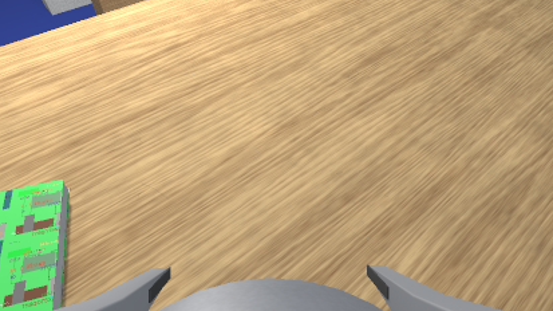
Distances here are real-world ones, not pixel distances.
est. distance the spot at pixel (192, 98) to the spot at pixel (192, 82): 1.5 inches
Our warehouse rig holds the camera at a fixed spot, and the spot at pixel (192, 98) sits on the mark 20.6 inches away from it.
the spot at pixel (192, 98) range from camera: 20.6 inches
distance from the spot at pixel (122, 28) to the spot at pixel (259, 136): 14 inches
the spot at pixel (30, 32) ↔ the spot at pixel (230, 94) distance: 88.7 inches
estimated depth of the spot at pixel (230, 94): 20.9 inches
